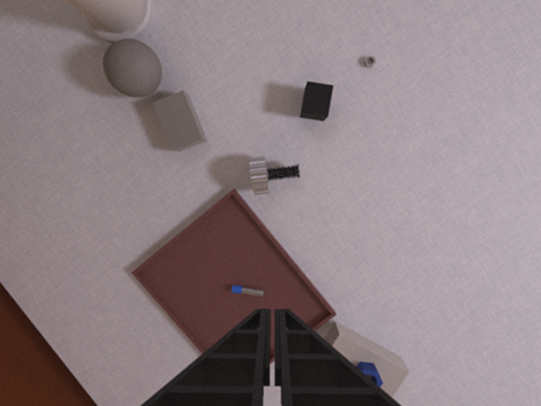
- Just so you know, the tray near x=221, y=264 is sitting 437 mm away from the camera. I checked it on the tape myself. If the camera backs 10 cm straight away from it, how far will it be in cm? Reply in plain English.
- Going by the figure you gave, it's 53.7 cm.
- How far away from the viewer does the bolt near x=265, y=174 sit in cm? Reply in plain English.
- The depth is 37.8 cm.
